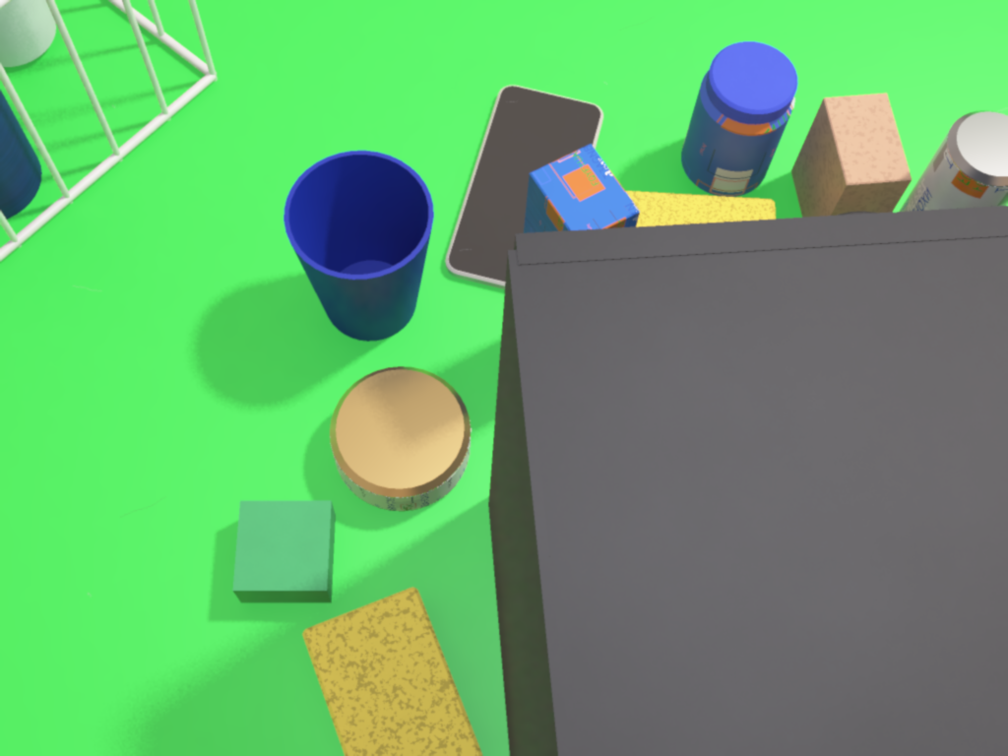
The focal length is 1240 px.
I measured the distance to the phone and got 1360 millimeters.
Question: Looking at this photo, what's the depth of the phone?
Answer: 1360 millimeters.

